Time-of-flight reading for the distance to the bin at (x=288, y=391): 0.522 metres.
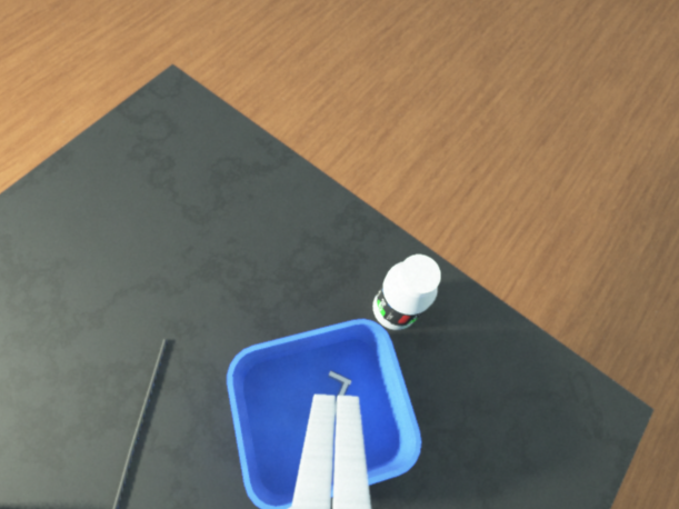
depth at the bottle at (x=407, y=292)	0.458 metres
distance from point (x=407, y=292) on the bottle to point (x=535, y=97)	2.26 metres
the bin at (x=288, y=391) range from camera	0.522 metres
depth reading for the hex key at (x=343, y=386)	0.521 metres
